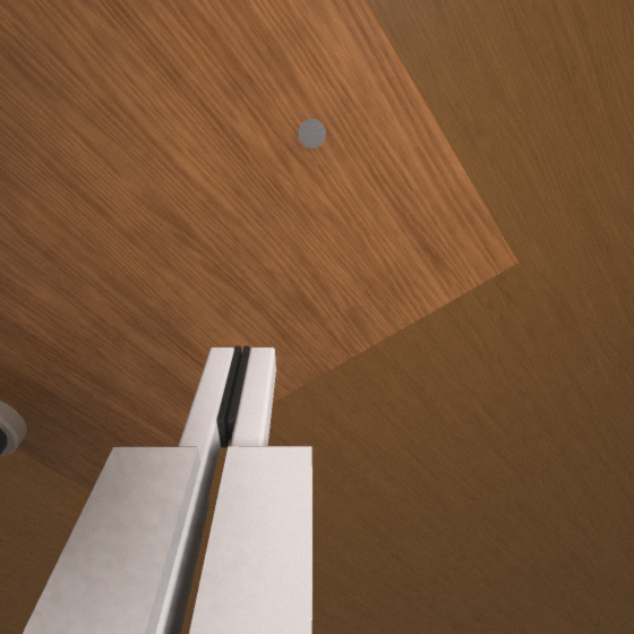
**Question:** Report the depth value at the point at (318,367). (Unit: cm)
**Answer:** Approximately 46 centimeters.

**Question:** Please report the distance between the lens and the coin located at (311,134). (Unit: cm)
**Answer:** Approximately 32 centimeters.

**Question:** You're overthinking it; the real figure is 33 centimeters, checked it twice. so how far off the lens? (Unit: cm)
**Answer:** 33 centimeters.

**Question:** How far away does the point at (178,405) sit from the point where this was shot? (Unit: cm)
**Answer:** Approximately 50 centimeters.

